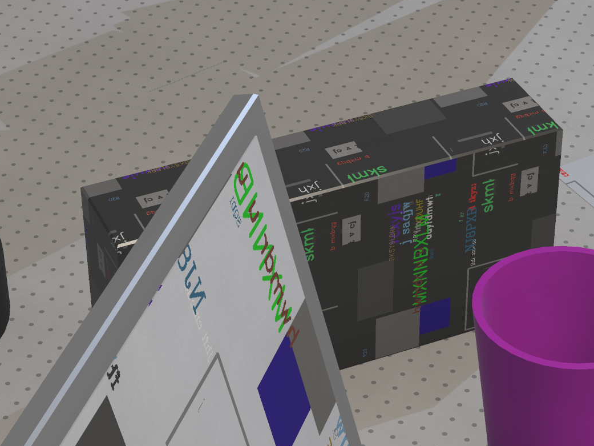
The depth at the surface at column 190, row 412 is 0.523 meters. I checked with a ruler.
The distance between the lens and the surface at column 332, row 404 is 0.611 meters.
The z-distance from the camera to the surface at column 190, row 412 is 0.523 meters.
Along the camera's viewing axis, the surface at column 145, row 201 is 0.709 meters out.
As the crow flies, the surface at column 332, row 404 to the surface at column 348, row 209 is 0.127 meters.
